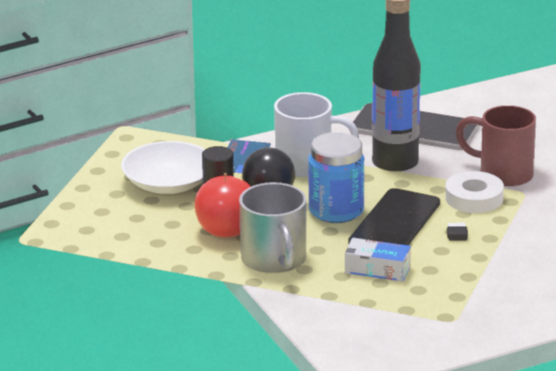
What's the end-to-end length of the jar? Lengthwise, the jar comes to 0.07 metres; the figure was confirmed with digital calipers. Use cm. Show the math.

Physical size ≈ 7.0 cm (given)
No estimate is needed, so the answer is 7.0 cm.
